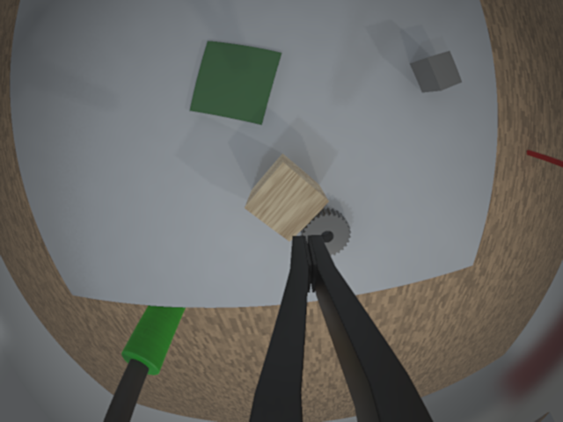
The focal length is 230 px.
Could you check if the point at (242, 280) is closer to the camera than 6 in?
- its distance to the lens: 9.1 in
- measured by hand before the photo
Nope.
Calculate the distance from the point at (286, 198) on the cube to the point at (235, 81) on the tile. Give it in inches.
From the point at (286, 198) on the cube to the point at (235, 81) on the tile it is 4 in.
